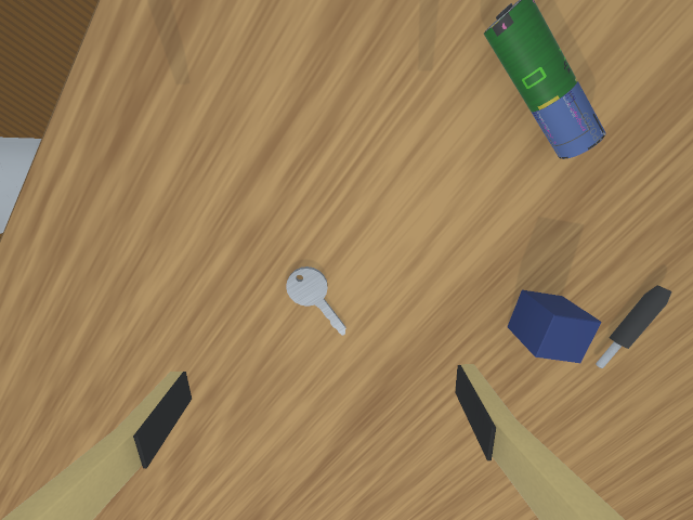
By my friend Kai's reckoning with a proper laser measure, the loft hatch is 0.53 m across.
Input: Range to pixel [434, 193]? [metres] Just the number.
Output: 0.154
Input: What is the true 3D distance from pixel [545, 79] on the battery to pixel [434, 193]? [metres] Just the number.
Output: 0.06
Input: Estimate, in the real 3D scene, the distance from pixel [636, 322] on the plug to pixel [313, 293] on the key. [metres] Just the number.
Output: 0.18
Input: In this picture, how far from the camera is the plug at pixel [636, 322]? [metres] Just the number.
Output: 0.172
